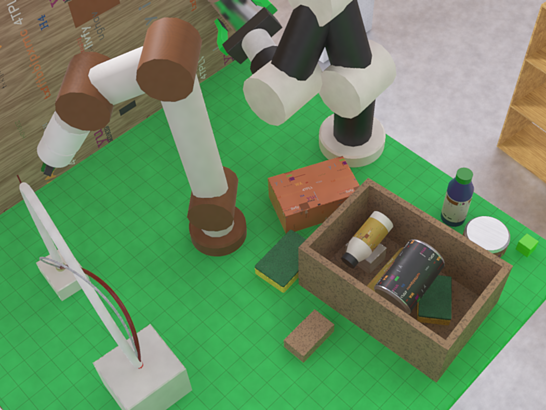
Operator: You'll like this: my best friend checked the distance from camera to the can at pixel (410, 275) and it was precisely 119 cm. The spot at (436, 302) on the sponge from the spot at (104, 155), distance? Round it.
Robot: It comes to 75 cm.
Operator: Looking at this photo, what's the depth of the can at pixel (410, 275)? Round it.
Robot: 119 cm, as you mentioned.
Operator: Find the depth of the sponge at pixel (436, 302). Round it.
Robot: That's 127 cm.
